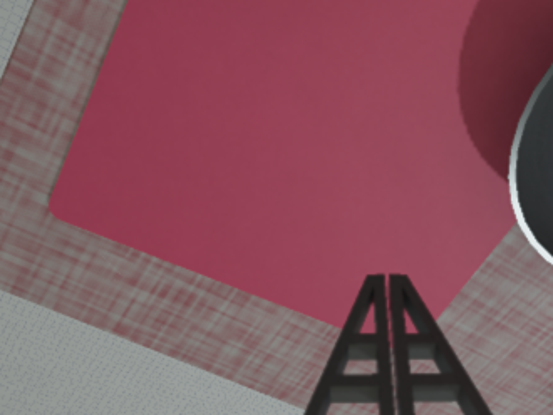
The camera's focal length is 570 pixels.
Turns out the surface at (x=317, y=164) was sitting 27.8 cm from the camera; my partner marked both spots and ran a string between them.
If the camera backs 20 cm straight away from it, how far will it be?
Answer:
47.8 cm
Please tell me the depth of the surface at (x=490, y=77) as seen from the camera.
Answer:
24.7 cm
